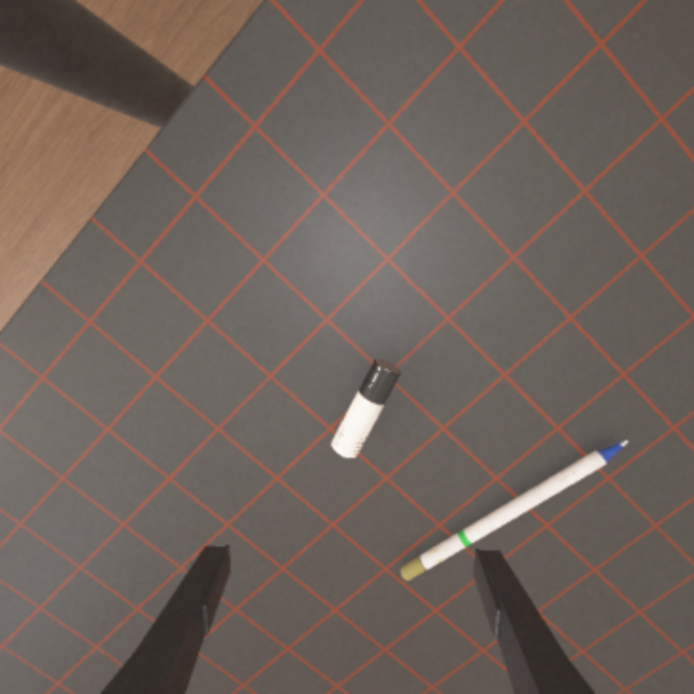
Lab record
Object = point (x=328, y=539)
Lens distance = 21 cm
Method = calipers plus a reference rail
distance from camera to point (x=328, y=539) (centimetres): 21
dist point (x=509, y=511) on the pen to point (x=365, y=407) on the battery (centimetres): 8.2
